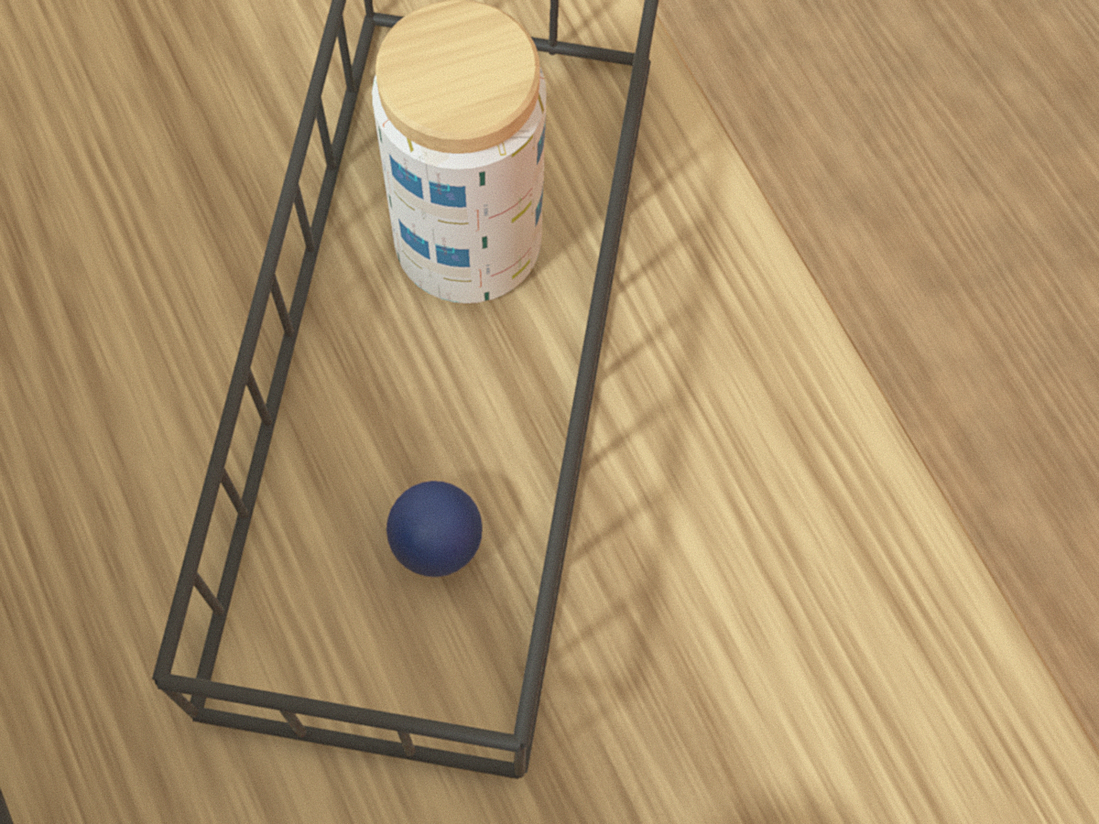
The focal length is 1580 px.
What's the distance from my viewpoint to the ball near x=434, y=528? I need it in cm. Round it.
68 cm
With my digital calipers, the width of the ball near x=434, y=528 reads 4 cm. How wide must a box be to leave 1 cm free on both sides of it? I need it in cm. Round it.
6 cm
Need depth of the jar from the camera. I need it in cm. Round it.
61 cm
